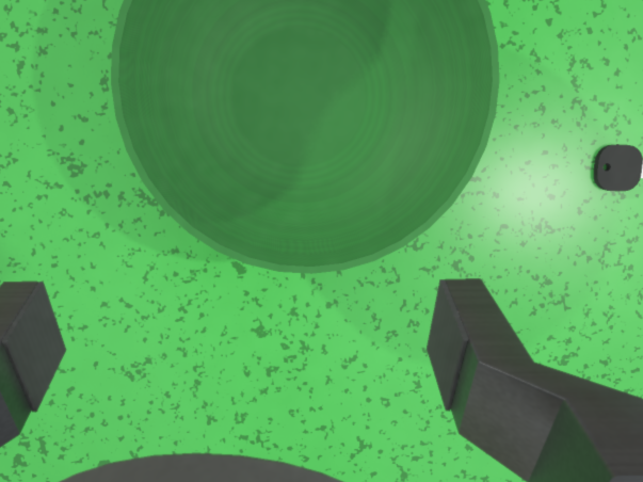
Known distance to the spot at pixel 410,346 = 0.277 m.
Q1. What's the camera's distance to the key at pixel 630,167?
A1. 0.278 m

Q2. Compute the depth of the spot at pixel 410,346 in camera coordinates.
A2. 0.277 m

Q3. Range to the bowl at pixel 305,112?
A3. 0.251 m

